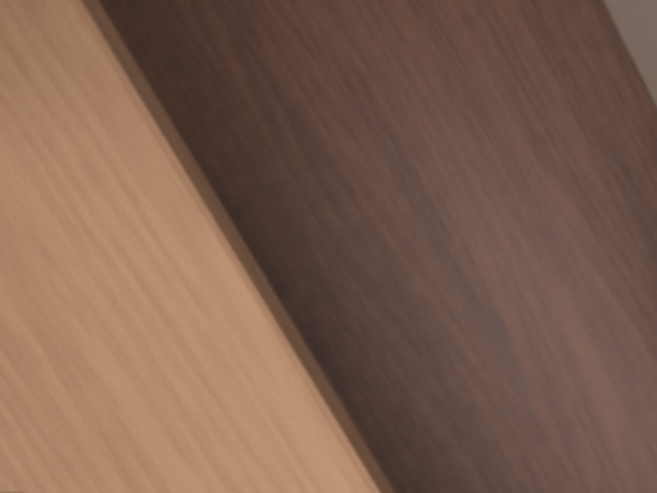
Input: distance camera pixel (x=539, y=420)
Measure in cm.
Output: Estimated at 95.5 cm.
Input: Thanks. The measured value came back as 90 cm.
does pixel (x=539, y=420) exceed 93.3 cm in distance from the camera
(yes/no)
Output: No
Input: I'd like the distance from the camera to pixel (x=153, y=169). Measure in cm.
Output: Depth: 27 cm.
